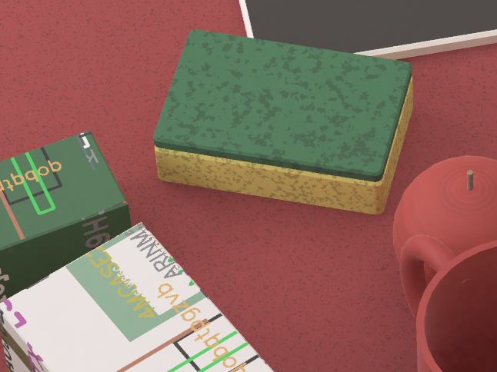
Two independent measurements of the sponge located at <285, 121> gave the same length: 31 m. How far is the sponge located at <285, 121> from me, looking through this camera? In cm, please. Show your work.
31 m can't be right, so I'll go by the picture.
Real size ≈ 10.1 cm
Edge pixels: (164, 102), (403, 140)
Size in pixels = √((403 − 164)² + (140 − 102)²) = 242 px
Focal length ≈ 3090 px
Distance from the camera = focal length × real size ÷ size in pixels = 3090 × 10.1 ÷ 242 = 129.0 cm
